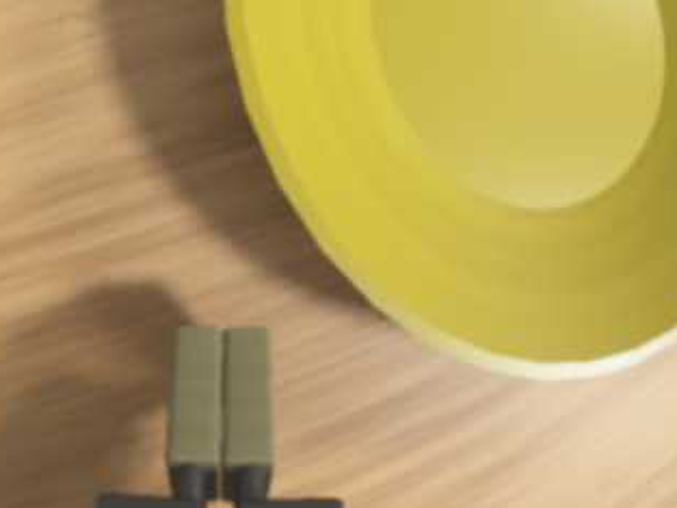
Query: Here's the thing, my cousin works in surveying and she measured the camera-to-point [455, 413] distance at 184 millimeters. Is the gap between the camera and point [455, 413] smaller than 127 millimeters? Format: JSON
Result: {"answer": false}
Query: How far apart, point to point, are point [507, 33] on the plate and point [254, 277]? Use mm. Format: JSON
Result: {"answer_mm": 96}
